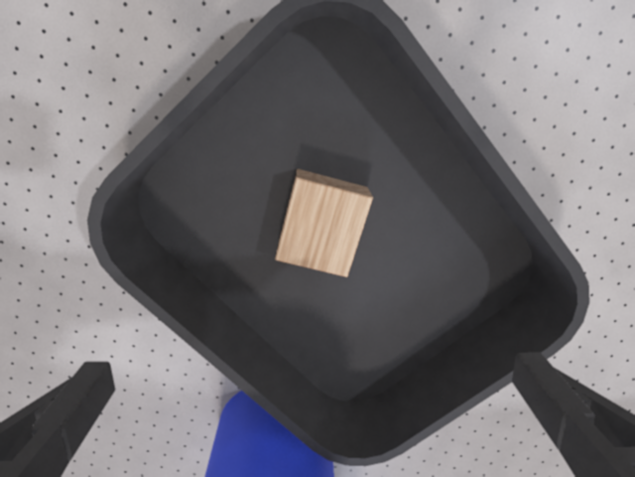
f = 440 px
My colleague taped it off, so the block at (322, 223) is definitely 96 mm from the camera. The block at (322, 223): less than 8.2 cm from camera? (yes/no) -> No
